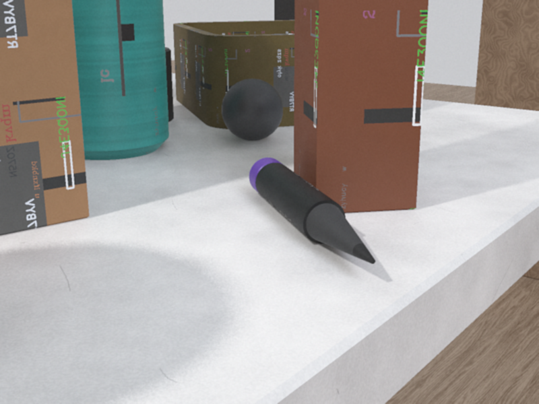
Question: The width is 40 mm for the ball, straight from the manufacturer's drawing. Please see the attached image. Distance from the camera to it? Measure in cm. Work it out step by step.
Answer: Physical size = 4.0 cm (given)
Endpoints: (222, 109), (282, 109)
Size in pixels = 282 − 222 = 60 px
Focal length ≈ 720 px
Distance = focal length × physical size ÷ size in pixels = 720 × 4.0 ÷ 60 = 48.0 cm
